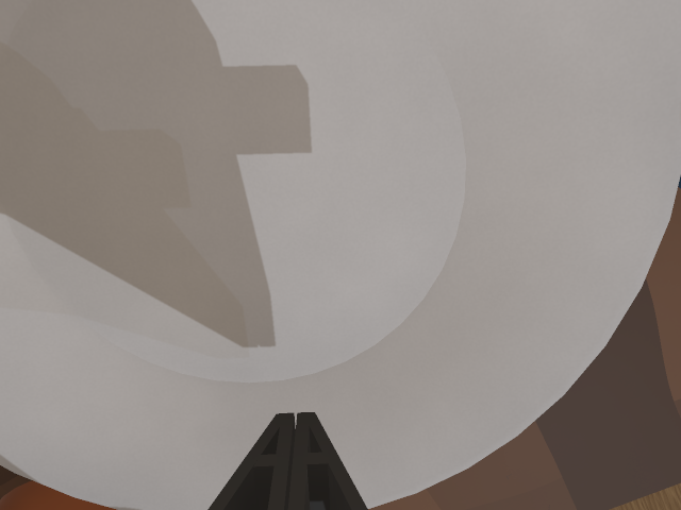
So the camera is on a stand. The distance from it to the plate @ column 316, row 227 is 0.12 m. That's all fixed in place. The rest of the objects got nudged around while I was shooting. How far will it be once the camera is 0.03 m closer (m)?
0.09 m
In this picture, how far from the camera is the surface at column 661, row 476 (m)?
0.168 m
